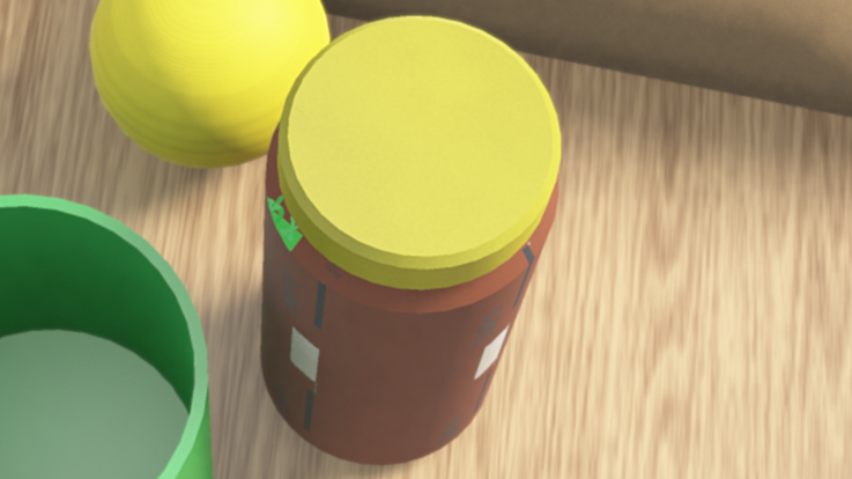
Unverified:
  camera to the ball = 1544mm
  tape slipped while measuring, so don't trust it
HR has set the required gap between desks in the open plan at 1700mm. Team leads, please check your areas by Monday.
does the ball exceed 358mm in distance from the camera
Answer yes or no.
Yes.

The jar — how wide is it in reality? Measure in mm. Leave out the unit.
61

